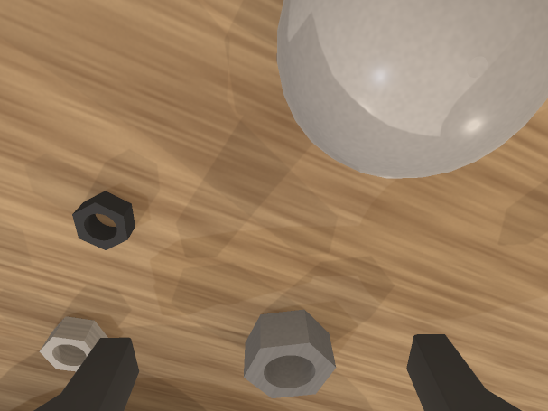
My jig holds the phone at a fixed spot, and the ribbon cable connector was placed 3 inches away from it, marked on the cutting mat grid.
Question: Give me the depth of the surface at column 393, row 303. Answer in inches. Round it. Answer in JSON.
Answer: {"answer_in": 5}

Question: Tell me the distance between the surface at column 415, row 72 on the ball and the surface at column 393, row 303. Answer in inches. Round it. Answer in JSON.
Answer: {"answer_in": 4}

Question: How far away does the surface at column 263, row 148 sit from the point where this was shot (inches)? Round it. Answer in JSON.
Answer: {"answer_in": 3}

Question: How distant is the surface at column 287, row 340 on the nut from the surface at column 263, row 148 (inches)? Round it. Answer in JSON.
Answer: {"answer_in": 2}

